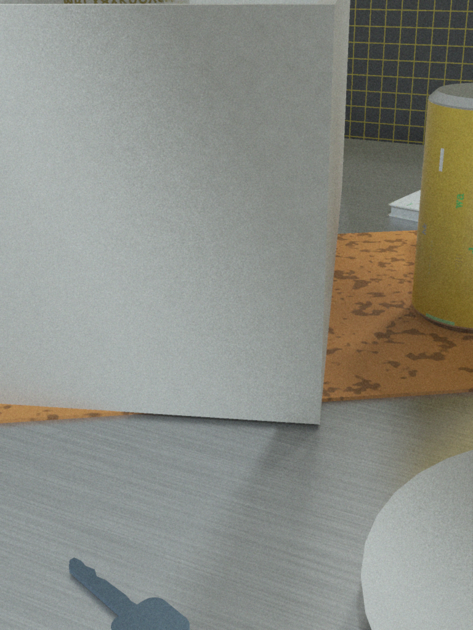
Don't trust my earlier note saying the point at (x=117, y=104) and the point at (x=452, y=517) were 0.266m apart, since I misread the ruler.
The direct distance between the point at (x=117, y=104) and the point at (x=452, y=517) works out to 0.193m.
